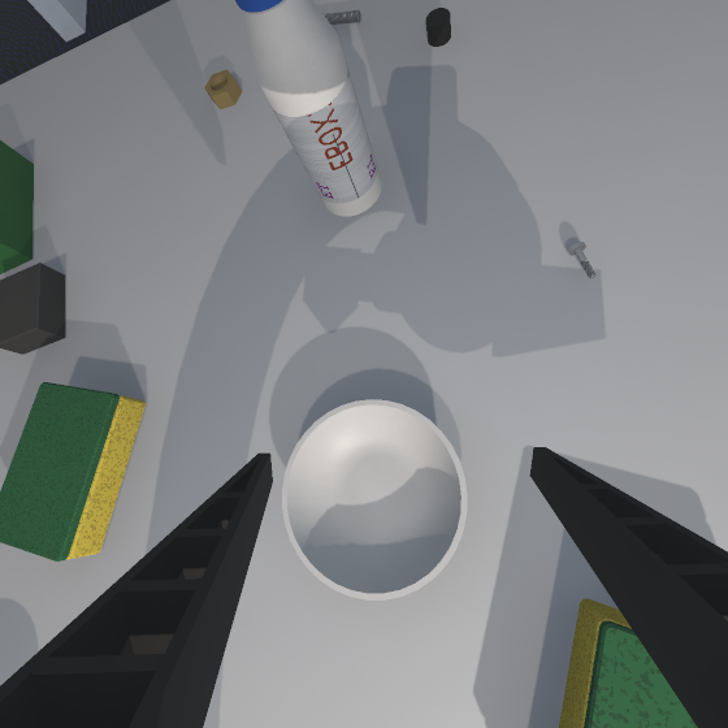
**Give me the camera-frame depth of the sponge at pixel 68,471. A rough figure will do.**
26 centimetres

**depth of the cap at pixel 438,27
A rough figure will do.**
30 centimetres

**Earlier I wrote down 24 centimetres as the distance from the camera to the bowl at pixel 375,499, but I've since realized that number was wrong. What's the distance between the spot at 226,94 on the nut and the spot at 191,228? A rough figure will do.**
12 centimetres

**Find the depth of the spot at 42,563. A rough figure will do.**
28 centimetres

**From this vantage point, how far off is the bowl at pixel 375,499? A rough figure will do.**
23 centimetres

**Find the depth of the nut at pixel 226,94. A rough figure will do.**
35 centimetres

